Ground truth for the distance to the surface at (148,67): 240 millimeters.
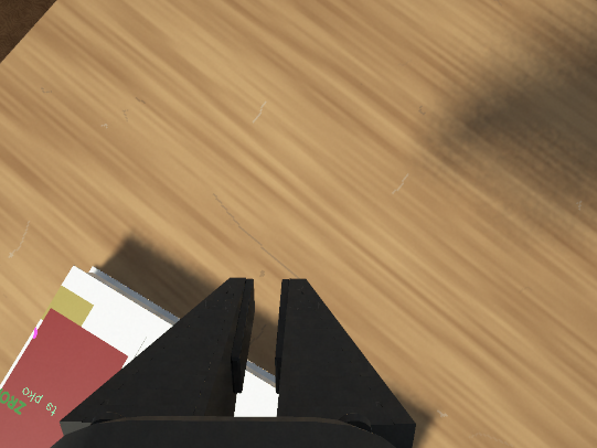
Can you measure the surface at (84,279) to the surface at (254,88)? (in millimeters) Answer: 113 millimeters.
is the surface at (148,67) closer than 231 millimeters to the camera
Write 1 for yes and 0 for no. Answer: 0
